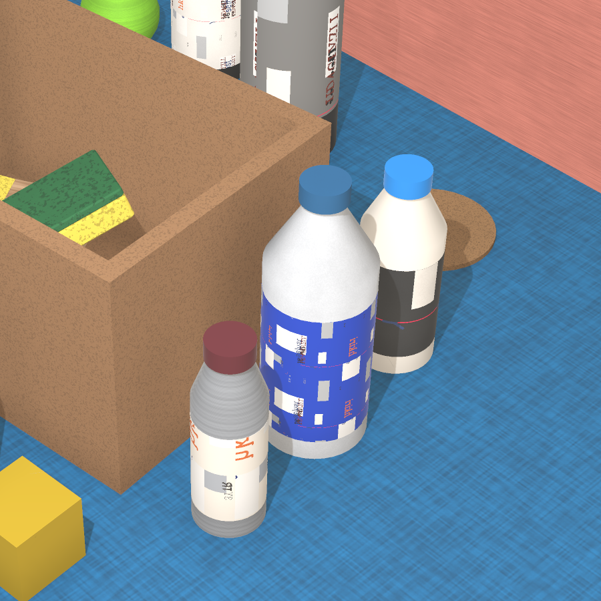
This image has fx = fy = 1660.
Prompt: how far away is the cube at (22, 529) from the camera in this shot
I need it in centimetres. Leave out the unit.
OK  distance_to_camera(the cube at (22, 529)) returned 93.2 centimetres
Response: 93.2

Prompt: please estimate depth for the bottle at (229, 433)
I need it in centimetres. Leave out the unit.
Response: 93.5

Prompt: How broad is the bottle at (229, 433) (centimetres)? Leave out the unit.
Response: 4.4

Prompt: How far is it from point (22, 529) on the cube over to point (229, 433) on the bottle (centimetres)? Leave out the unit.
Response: 12.8

